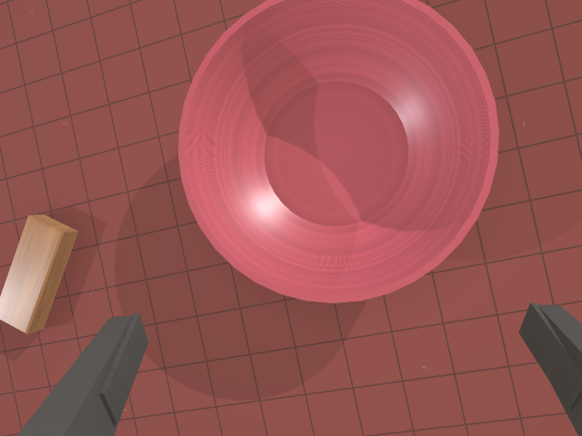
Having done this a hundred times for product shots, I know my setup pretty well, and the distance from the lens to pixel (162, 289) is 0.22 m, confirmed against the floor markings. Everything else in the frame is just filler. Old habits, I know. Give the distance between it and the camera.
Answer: 0.22 m.
